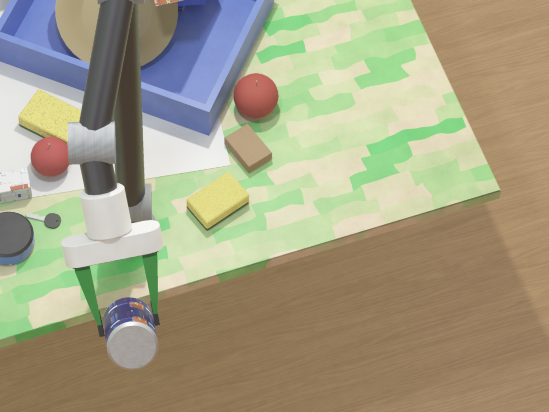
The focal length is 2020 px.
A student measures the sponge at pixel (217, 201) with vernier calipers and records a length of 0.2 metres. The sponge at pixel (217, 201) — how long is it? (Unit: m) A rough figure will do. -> 0.2 metres
